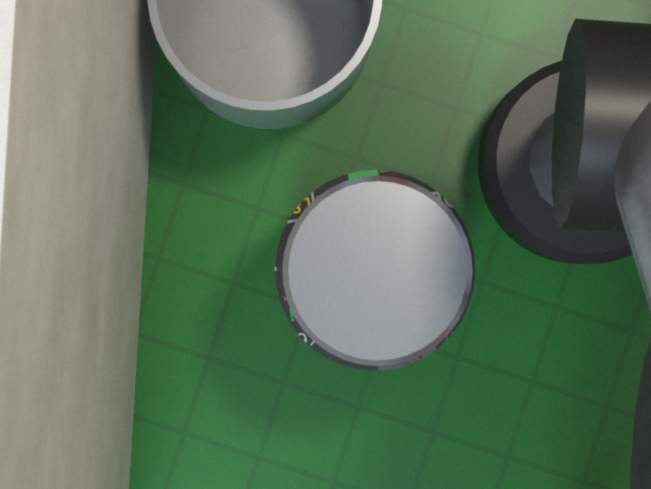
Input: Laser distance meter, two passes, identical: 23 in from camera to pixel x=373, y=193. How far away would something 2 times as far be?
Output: 46 in.
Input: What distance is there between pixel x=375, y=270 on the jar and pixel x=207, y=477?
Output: 5.8 in.
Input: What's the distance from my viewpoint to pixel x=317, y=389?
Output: 27.1 in.
